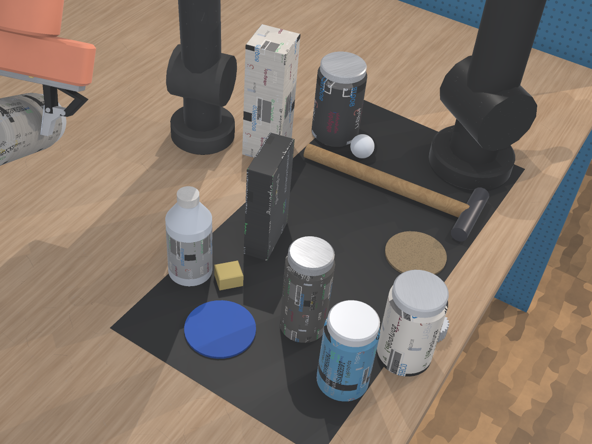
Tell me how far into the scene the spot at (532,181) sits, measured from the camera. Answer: 54.4 inches
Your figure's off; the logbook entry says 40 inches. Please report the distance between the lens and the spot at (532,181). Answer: 40 inches
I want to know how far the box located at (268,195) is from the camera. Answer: 32.3 inches
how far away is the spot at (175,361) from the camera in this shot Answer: 30.8 inches
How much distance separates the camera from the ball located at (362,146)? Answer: 39.5 inches
